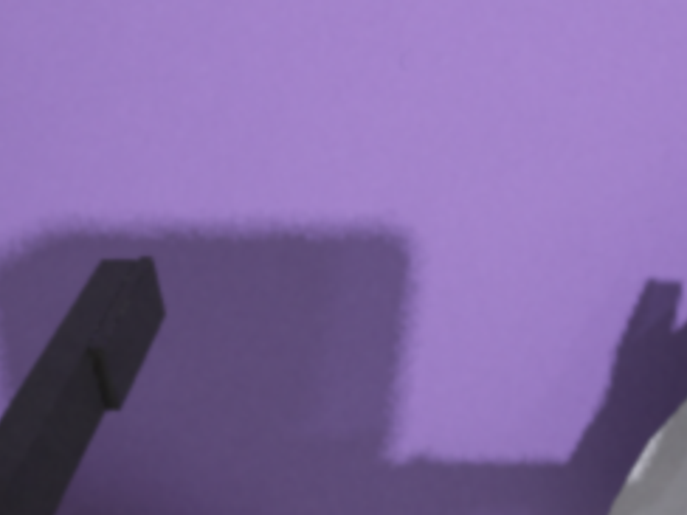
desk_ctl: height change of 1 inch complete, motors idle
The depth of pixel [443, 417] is 6 inches.
